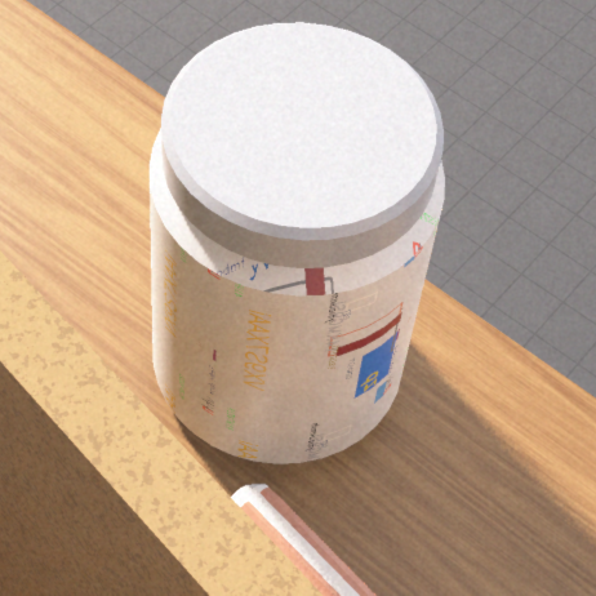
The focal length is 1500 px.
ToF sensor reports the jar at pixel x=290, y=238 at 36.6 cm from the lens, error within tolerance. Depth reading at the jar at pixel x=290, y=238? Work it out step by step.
Distance = 36.6 cm (as stated)
No estimate is needed, so the answer is 36.6 cm.
